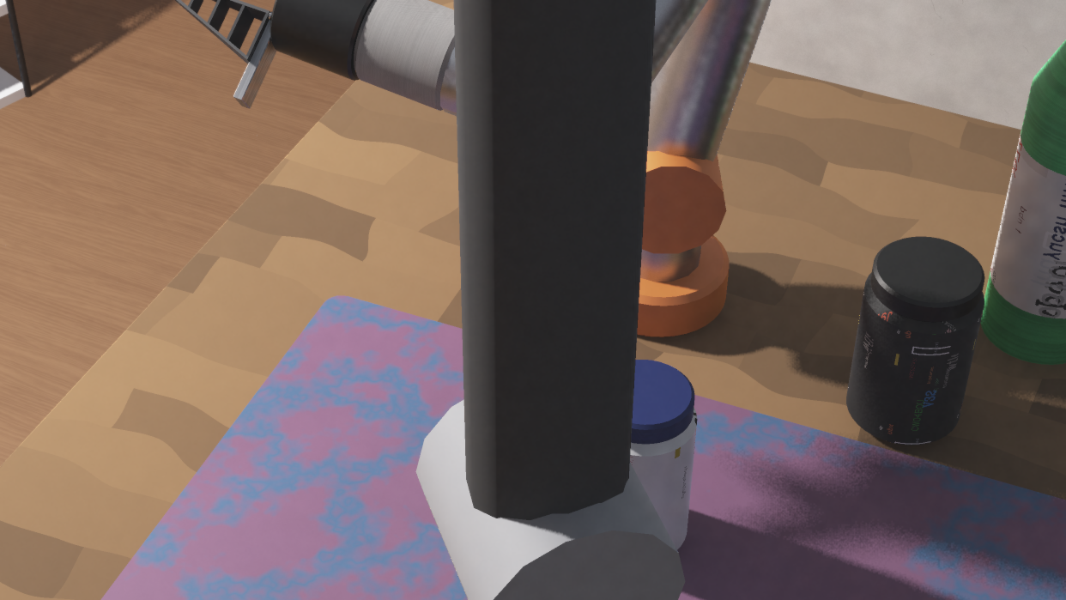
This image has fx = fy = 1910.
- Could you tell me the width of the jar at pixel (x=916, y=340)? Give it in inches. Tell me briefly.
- The span of the jar at pixel (x=916, y=340) from edge to edge is 2.7 in.
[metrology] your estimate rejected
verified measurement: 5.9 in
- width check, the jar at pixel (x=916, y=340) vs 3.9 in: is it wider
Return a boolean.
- true
